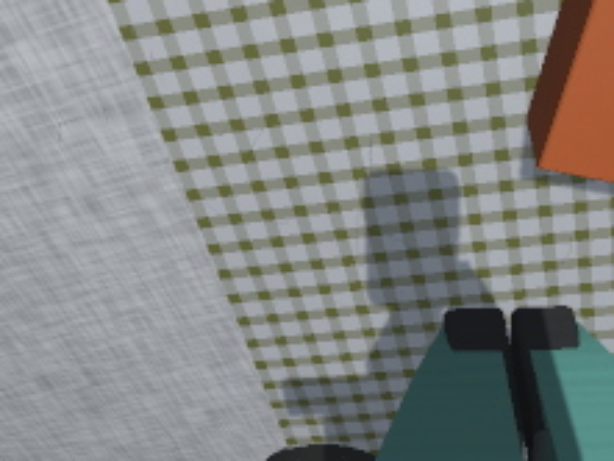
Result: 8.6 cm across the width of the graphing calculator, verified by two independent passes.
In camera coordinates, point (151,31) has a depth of 23.8 cm.
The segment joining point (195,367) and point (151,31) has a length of 17.3 cm.
